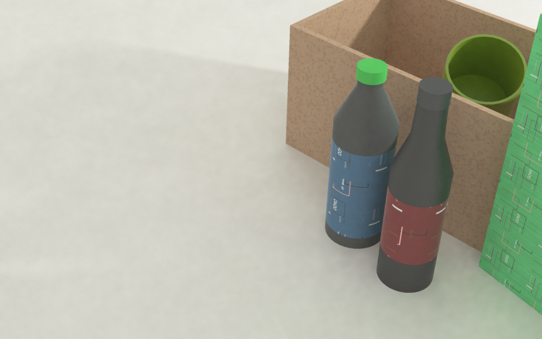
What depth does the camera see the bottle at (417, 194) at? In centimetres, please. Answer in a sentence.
It's 73.6cm away.
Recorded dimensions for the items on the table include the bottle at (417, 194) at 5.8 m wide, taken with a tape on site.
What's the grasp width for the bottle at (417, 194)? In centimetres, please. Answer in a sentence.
I think there's been a mix-up: it looks like 5.8cm, not 5.8 m.
